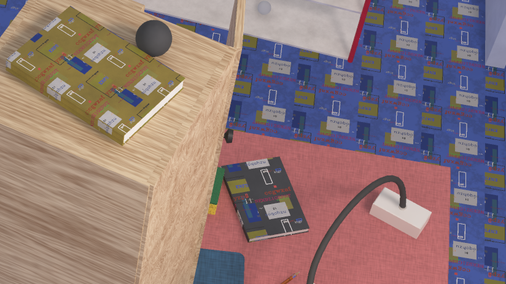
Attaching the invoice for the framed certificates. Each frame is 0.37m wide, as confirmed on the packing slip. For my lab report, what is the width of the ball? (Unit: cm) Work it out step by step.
Distance ≈ 223.5 cm
Endpoints: (139, 28), (169, 47)
Size in the image = √((169 - 139)² + (47 - 28)²) = 36 px
Focal length ≈ 1460 px
Real size = distance × size in the image / focal length = 223.5 × 36 / 1460 = 5.5 cm
